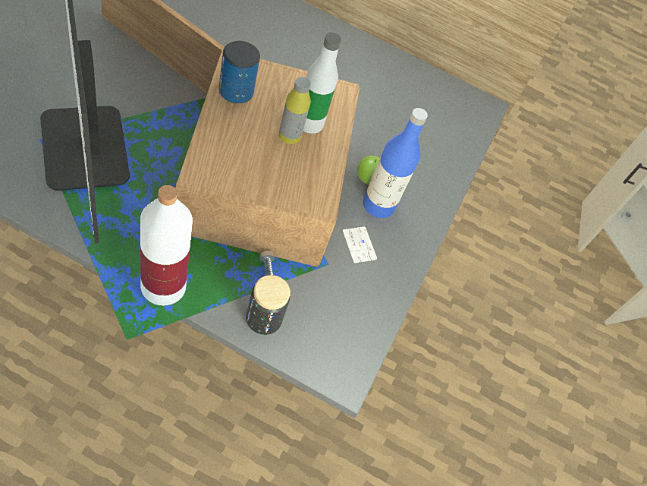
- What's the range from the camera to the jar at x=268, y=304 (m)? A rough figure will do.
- ~1.3 m.
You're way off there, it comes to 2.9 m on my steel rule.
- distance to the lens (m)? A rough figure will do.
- 2.9 m.
